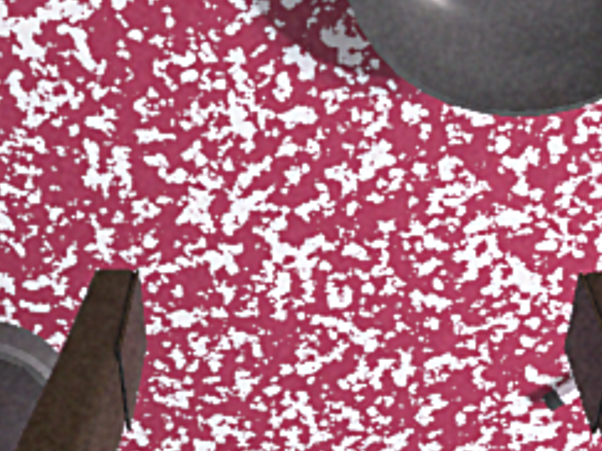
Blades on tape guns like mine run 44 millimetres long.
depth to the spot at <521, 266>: 535 millimetres
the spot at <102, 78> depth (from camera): 463 millimetres
